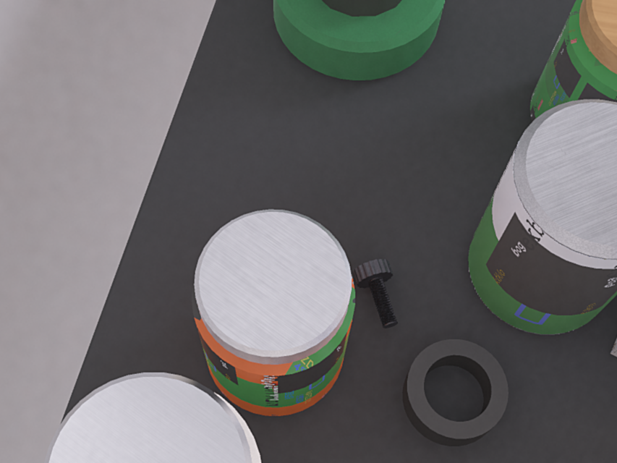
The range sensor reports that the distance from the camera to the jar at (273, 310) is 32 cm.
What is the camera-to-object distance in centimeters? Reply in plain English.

Depth: 32 cm.

